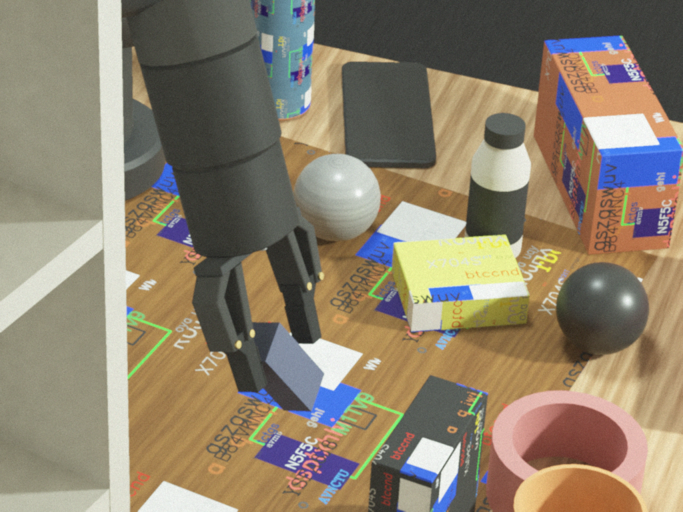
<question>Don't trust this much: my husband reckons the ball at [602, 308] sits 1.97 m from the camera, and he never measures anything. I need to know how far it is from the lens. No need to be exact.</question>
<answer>1.54 m</answer>
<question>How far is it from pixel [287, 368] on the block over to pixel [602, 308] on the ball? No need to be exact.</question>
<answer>0.31 m</answer>
